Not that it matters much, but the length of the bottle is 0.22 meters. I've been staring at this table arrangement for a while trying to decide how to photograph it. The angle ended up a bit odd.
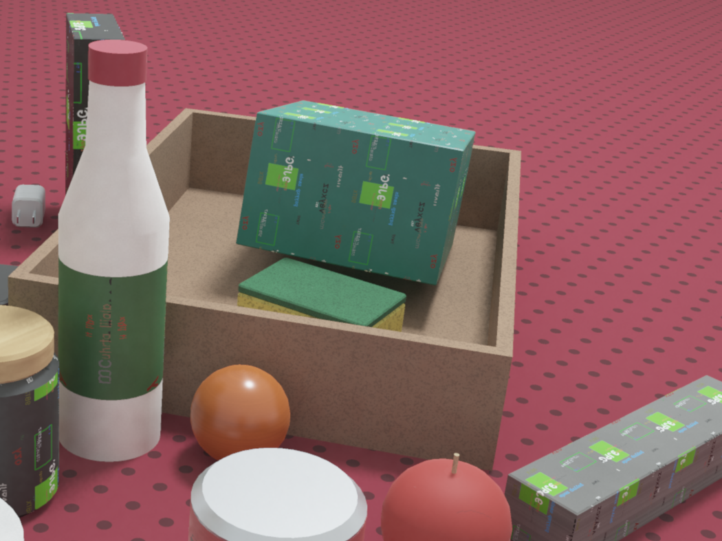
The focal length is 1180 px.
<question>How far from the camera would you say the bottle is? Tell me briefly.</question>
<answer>That's 0.581 meters.</answer>
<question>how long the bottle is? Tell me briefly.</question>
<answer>0.22 meters end to end.</answer>
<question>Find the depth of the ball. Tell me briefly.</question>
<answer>Depth: 0.6 meters.</answer>
